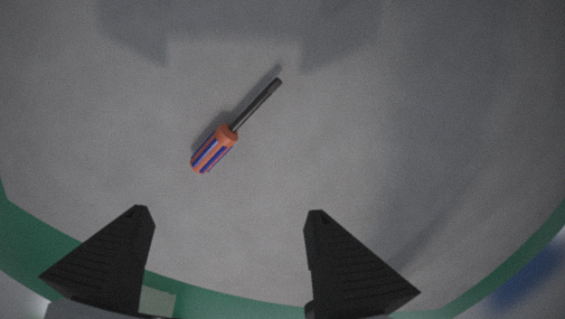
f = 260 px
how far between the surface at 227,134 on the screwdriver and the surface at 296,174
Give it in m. 0.07 m
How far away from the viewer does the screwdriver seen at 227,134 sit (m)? 0.169 m
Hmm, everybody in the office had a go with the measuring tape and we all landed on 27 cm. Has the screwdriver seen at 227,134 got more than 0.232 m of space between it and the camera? yes
